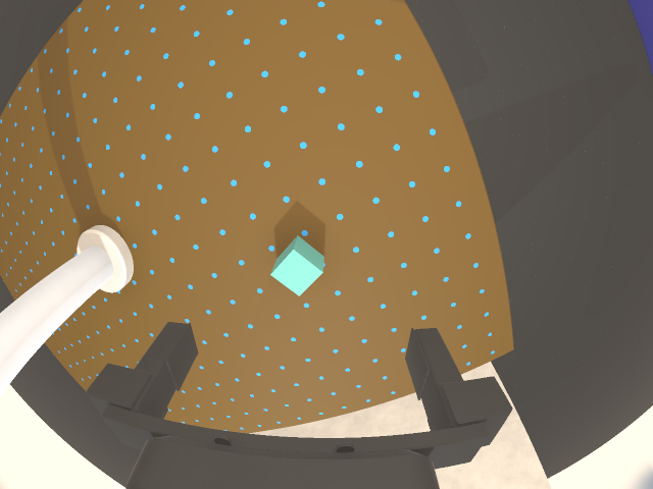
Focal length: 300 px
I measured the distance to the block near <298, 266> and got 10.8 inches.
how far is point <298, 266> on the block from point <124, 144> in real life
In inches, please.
9.3
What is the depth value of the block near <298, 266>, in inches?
10.8
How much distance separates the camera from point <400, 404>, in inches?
24.8
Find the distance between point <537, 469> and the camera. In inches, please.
12.9
